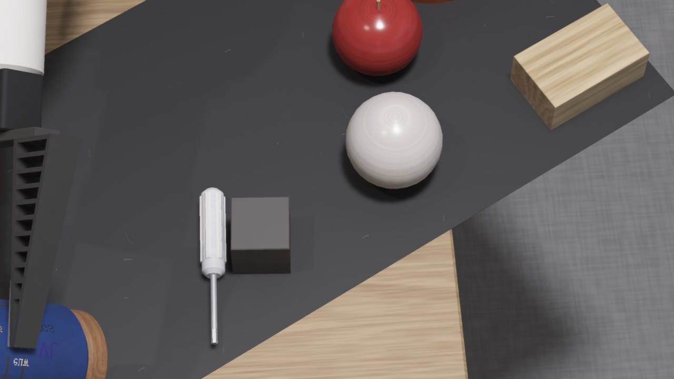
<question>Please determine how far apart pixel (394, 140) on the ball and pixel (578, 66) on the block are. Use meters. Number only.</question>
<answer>0.15</answer>
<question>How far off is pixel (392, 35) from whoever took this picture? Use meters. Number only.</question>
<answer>1.37</answer>
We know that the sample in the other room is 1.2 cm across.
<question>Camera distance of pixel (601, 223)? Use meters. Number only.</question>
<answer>2.07</answer>
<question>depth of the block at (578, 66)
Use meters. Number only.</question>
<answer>1.39</answer>
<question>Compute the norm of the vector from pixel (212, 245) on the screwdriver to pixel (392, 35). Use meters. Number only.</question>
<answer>0.19</answer>
